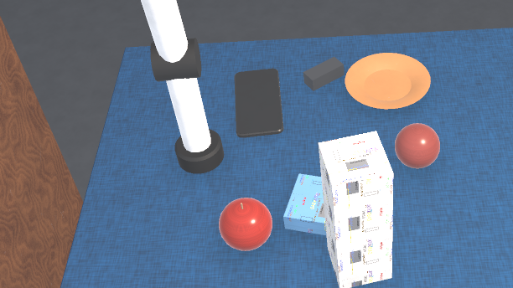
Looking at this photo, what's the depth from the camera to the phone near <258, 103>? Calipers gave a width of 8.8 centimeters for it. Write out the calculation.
Actual size ≈ 8.8 cm (your figure)
Opposite edges: (236, 105), (280, 101)
Size in the image = √((280 - 236)² + (105 - 101)²) = 44 px
Focal length ≈ 760 px
Depth = focal length × actual size / size in the image = 760 × 8.8 / 44 = 152.0 cm
